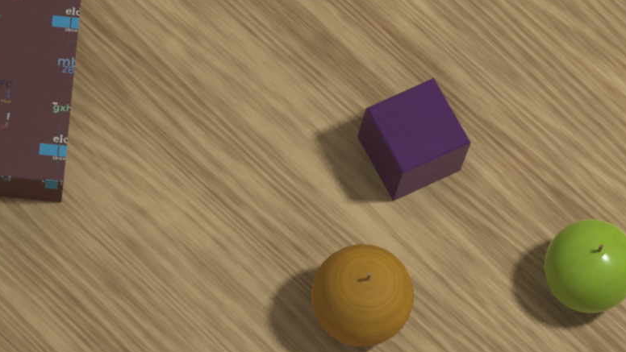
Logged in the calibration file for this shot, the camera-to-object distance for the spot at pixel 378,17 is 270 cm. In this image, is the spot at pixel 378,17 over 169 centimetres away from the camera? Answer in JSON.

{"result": true}

